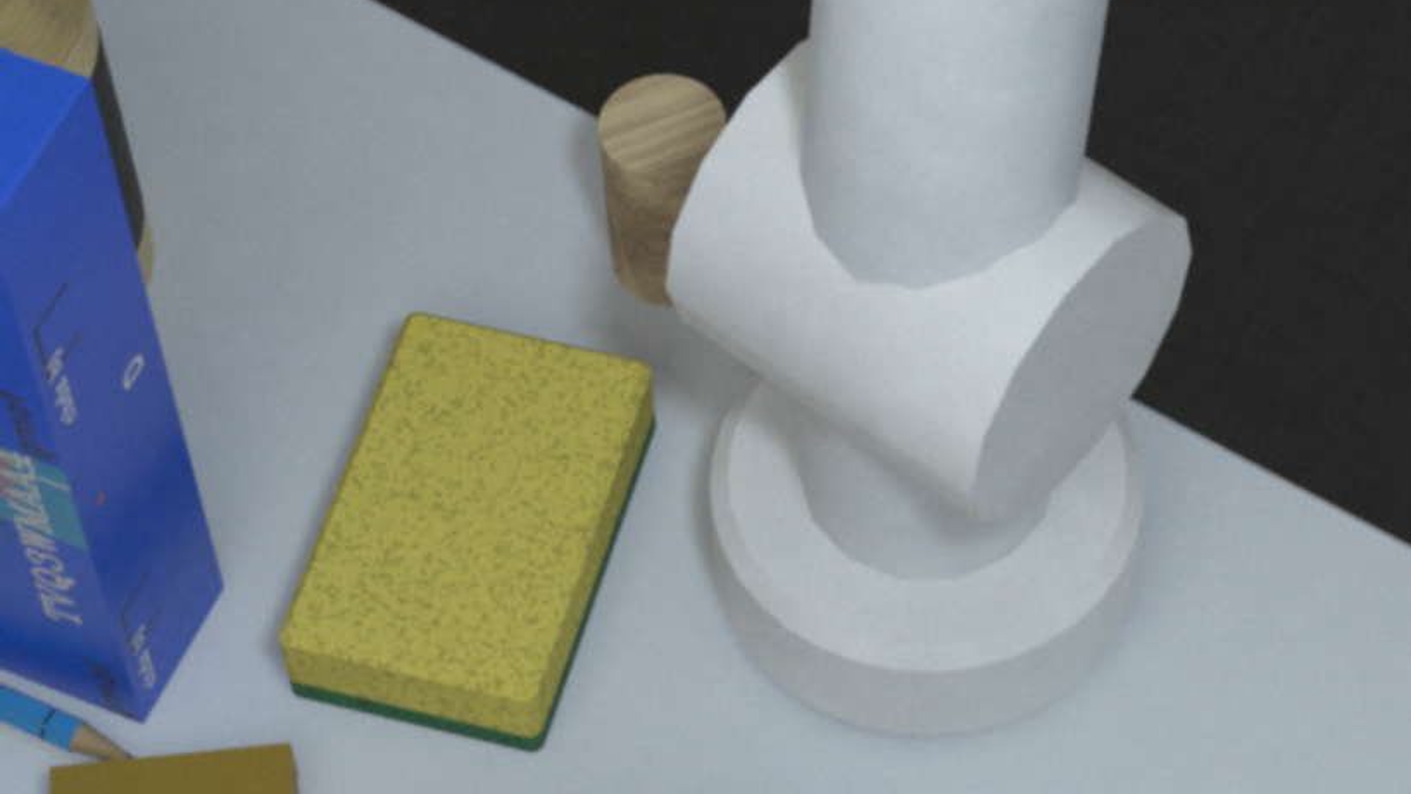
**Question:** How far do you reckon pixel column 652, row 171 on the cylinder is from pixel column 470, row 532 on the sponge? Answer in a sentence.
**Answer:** As the crow flies, pixel column 652, row 171 on the cylinder to pixel column 470, row 532 on the sponge is 89 millimeters.

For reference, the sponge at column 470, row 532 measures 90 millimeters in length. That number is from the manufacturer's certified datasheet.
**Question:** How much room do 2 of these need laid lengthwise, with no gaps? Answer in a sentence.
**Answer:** Going by the figure you gave, it's 180 millimeters.

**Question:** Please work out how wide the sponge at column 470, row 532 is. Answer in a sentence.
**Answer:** The sponge at column 470, row 532 measures 60 millimeters across.

